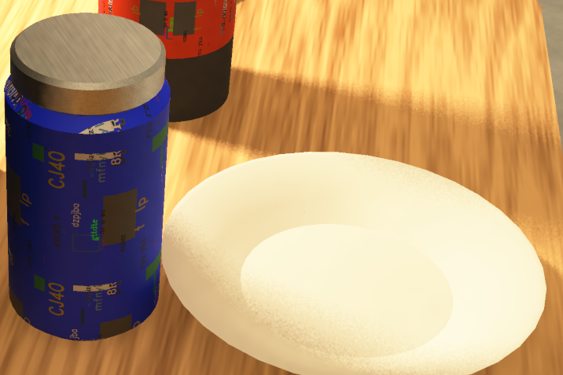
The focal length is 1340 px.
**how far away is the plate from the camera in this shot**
about 62.7 cm

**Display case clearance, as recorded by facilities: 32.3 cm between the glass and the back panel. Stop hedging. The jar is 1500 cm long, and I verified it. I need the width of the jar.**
about 6.6 cm

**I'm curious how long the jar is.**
About 14 cm, going by the photo. Is 1500 cm a typo?

